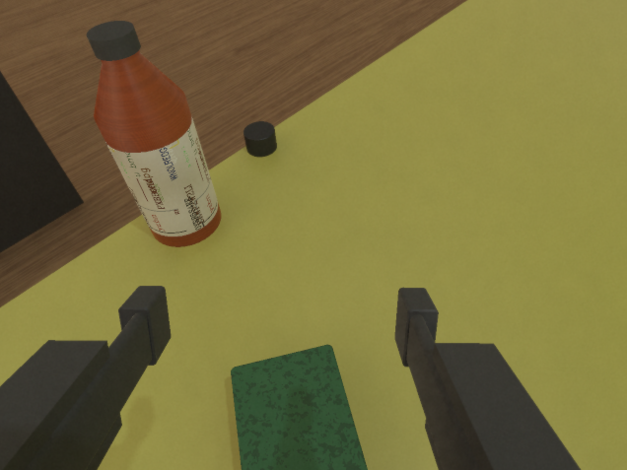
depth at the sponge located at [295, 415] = 10.2 inches
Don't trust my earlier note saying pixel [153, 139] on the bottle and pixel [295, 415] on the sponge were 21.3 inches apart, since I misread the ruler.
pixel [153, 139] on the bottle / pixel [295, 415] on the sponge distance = 8.3 inches
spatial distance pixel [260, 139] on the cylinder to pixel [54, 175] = 47.7 inches
